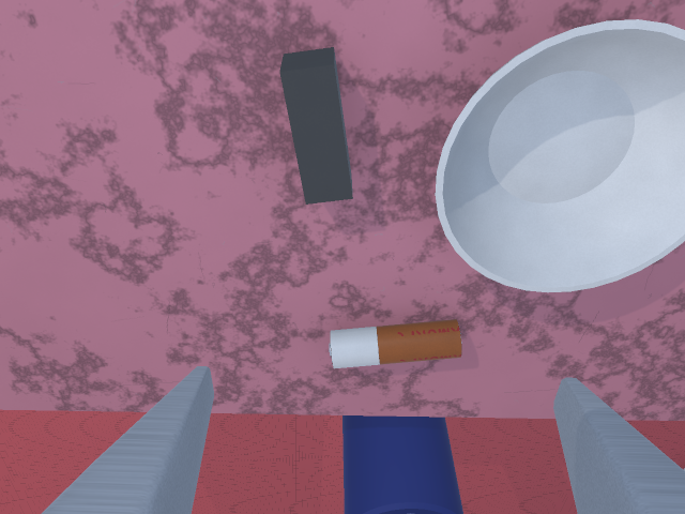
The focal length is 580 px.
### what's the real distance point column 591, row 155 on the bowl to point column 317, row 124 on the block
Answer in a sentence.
The distance is about 12.6 cm.

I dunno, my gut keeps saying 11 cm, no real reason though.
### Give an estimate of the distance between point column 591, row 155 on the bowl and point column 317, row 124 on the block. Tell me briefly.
Approximately 12.6 cm.

